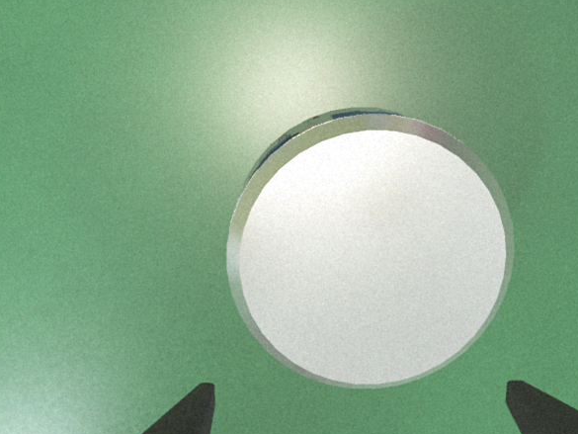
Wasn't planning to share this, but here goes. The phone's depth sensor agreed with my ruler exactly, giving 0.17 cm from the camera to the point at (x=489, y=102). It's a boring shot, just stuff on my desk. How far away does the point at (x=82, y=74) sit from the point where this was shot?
About 19.1 cm.
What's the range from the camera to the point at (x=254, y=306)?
About 17.5 cm.
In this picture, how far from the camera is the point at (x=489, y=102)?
0.17 cm can't be right. It looks like about 19.5 cm.
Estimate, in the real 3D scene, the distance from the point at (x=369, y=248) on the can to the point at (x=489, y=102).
roughly 6.8 cm
